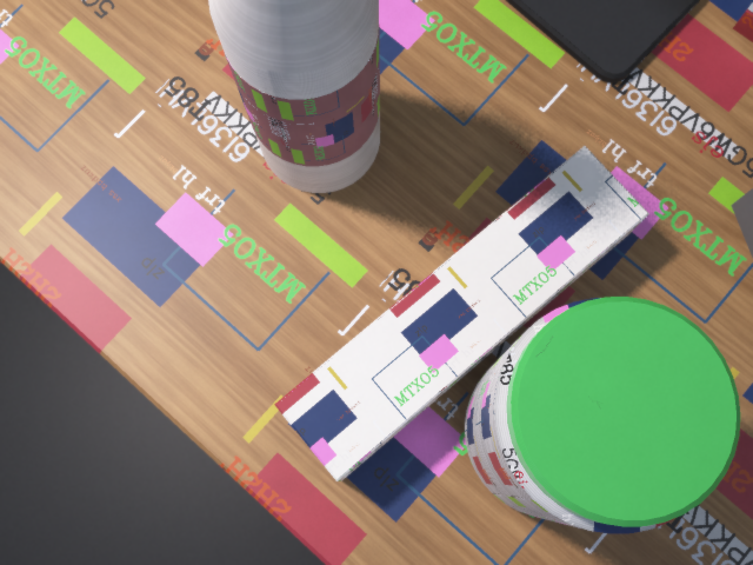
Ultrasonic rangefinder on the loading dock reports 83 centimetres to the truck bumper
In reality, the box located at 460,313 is 4.2 centimetres wide.
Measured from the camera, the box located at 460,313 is 40.3 centimetres away.
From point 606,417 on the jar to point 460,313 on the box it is 12.2 centimetres.
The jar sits 28.9 centimetres from the camera.
